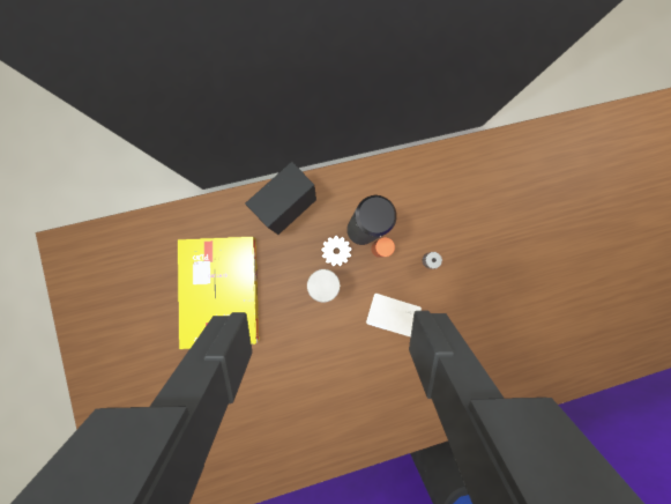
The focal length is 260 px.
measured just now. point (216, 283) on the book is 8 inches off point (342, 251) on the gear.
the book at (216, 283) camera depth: 16 inches
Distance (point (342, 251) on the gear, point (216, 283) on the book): 8 inches
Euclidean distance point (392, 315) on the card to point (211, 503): 16 inches
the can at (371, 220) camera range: 12 inches
